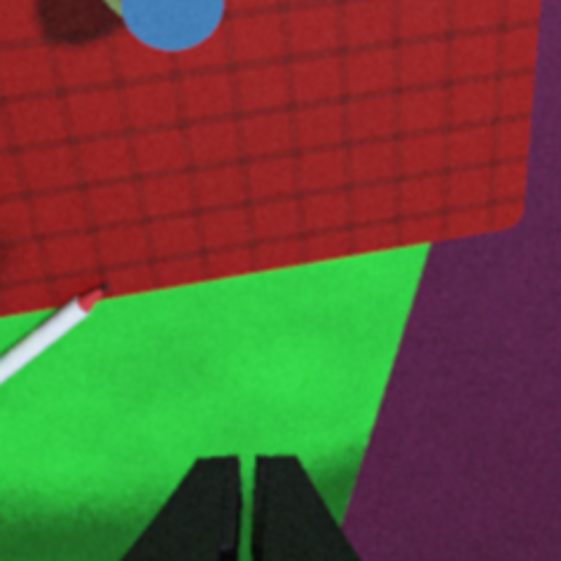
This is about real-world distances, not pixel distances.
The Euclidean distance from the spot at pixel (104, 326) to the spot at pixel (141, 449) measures 9.6 centimeters.
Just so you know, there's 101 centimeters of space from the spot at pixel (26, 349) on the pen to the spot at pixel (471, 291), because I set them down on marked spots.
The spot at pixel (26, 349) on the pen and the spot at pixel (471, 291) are 101 centimeters apart.
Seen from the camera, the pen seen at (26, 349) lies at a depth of 48.3 centimeters.
